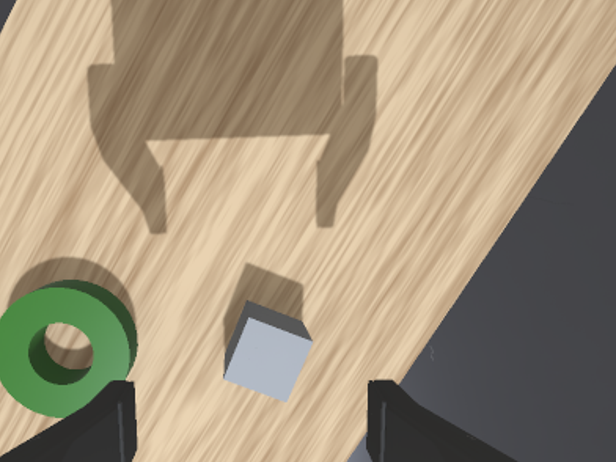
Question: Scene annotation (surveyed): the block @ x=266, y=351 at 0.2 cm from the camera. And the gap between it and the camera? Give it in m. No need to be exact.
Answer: It looks closer to 0.2m, so I'd double-check that 0.2 cm.

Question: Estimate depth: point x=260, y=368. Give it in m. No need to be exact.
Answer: around 0.2m

